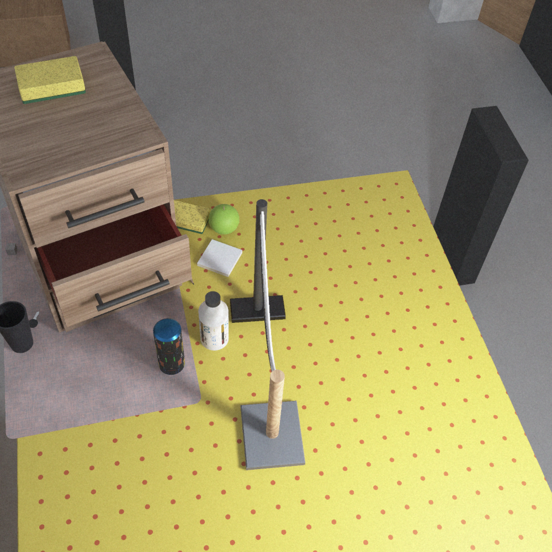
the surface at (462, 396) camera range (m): 1.5
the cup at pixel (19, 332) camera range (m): 1.4
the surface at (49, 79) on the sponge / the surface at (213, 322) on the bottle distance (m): 0.5
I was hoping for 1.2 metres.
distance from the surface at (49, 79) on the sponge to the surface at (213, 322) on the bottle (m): 0.5
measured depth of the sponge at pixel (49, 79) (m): 1.3
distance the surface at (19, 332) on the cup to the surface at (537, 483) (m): 1
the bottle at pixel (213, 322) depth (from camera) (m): 1.4
